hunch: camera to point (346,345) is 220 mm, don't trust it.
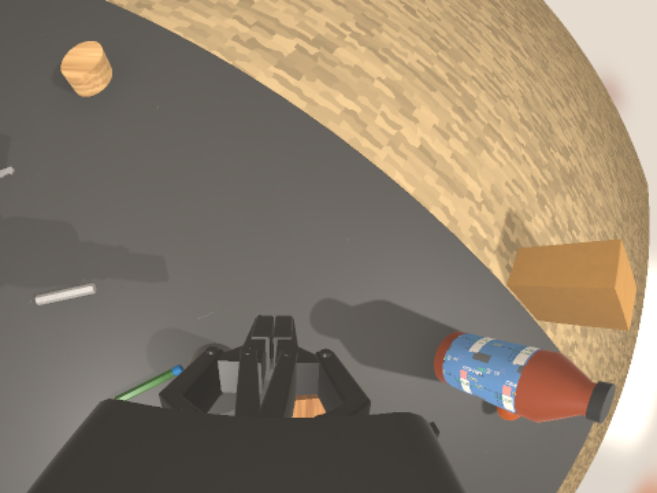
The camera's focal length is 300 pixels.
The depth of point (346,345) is 266 mm.
